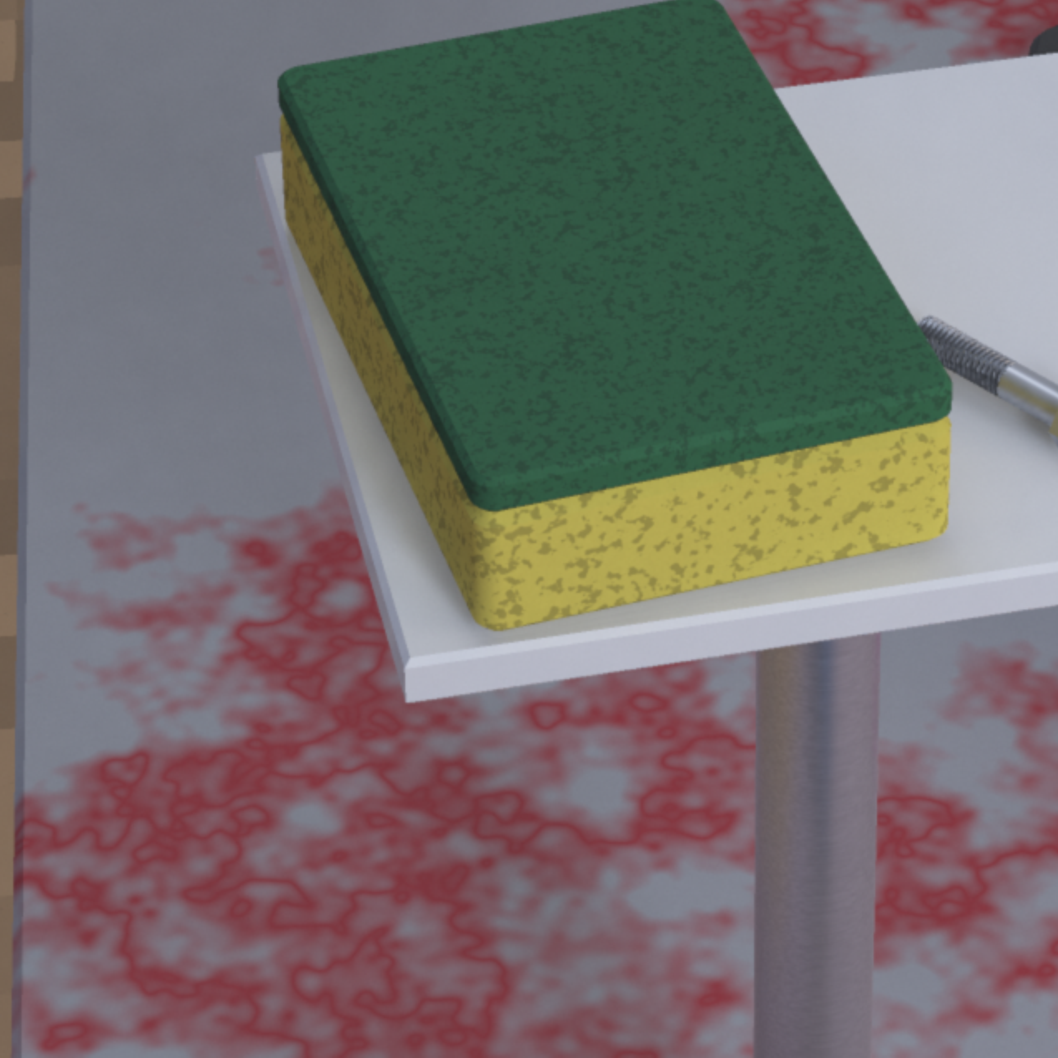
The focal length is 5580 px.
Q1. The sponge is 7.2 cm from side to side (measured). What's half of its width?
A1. 3.6 cm.

